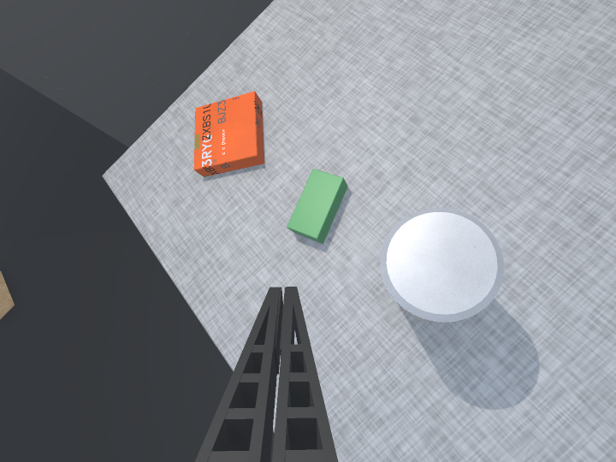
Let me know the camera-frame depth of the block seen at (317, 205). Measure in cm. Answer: 32.5
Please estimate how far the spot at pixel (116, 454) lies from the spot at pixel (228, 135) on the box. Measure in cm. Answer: 131.9
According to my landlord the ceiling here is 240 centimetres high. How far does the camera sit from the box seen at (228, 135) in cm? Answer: 38.2
